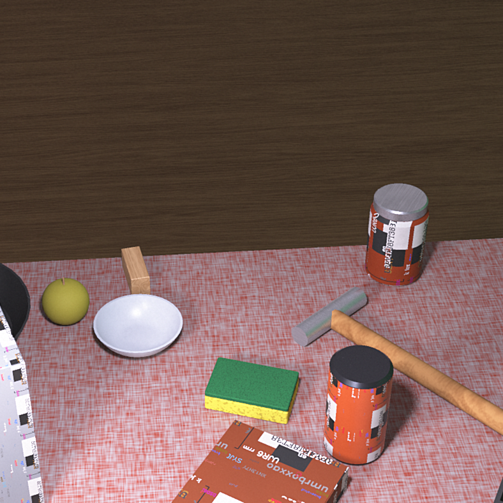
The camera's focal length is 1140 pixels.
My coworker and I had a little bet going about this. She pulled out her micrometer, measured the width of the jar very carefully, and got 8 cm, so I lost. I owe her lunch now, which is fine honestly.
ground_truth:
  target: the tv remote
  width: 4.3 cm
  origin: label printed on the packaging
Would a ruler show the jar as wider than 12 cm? Nope.
